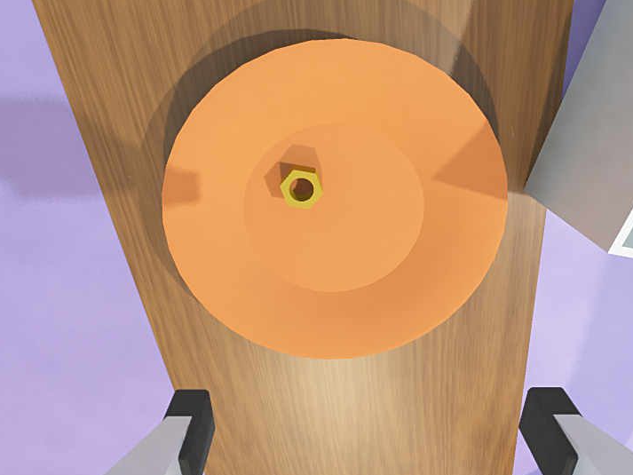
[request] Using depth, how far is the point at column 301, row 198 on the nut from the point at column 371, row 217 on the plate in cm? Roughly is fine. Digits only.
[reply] 4
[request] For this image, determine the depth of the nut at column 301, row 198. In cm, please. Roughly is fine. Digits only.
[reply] 22
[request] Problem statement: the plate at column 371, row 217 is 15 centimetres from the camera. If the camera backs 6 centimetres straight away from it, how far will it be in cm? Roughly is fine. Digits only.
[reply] 21
